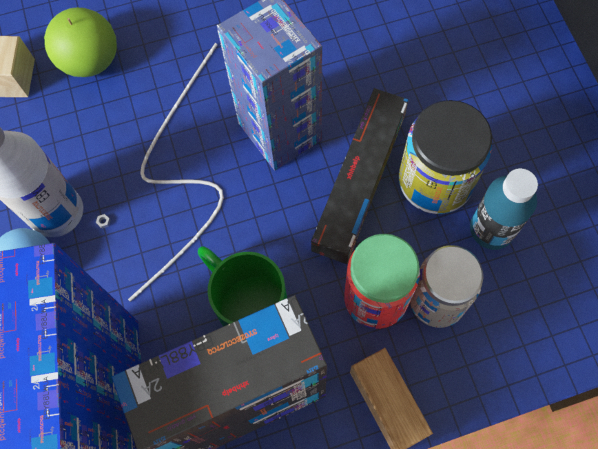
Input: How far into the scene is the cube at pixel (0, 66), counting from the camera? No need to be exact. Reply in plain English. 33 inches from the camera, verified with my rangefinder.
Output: The camera is 33 inches from the cube at pixel (0, 66).
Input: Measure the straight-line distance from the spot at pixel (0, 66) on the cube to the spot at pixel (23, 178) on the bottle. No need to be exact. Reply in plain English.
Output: Straight line: 8 inches.
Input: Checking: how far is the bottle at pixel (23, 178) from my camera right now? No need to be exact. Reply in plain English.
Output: That's 27 inches.
